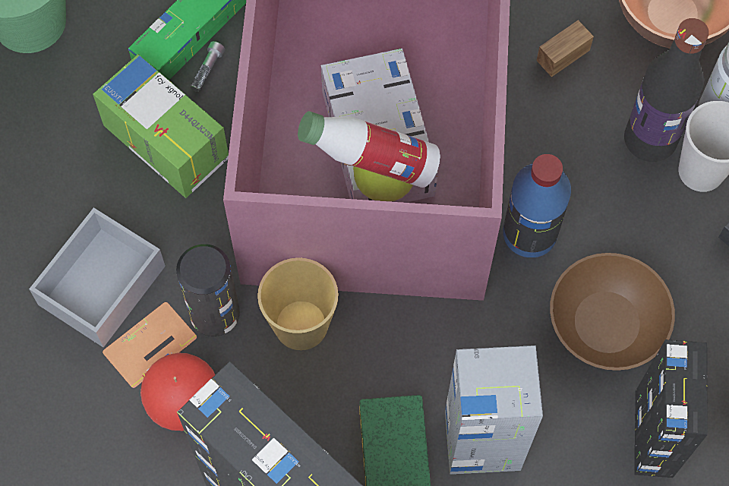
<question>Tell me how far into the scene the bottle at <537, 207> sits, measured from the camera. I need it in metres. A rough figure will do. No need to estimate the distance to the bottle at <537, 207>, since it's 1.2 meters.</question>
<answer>Along the camera's viewing axis, the bottle at <537, 207> is 1.2 meters out.</answer>
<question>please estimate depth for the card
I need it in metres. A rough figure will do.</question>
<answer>The camera sees the card at a depth of 1.3 meters.</answer>
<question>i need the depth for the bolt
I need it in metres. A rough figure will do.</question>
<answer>The camera sees the bolt at a depth of 1.3 meters.</answer>
